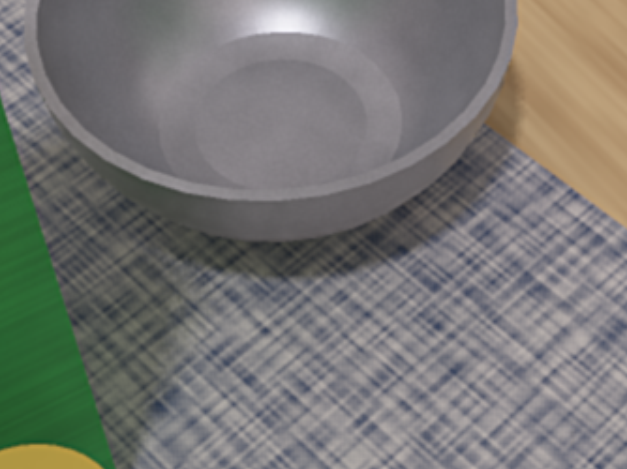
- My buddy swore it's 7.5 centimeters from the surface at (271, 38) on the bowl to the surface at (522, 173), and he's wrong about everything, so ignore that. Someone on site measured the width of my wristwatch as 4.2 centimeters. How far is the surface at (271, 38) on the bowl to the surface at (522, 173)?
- 8.1 centimeters.
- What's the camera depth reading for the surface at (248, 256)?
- 37.9 centimeters.
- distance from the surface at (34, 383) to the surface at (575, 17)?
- 20.9 centimeters.
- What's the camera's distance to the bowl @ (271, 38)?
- 41.6 centimeters.
